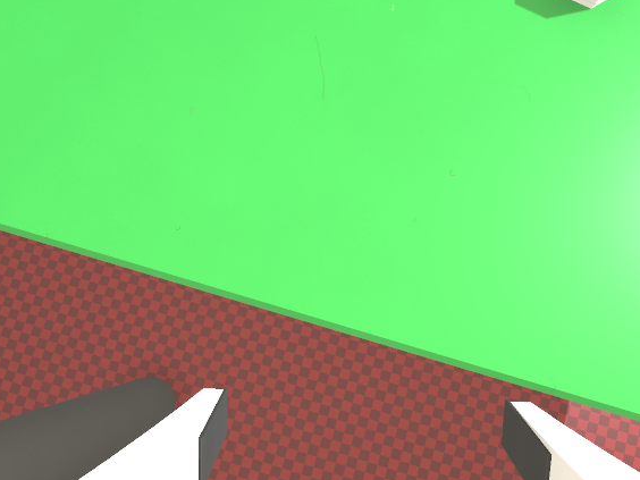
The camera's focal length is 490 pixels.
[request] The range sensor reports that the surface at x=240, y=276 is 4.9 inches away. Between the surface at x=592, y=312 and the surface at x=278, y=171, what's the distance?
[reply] 3.4 inches
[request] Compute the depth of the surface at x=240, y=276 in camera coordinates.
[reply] 4.9 inches
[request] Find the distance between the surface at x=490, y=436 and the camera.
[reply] 26.7 inches
